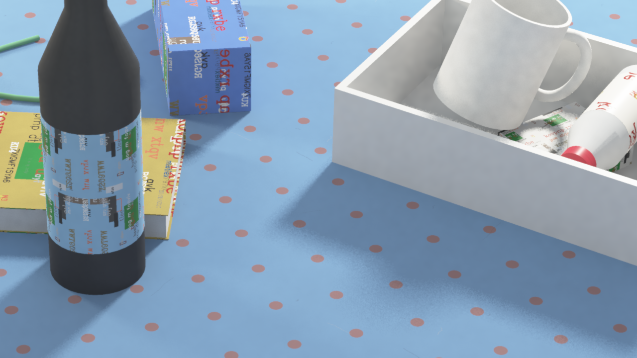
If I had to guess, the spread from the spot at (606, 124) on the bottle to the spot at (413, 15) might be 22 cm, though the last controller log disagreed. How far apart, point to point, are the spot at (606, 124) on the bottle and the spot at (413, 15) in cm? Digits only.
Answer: 35
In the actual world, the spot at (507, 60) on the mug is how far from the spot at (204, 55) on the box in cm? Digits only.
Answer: 27
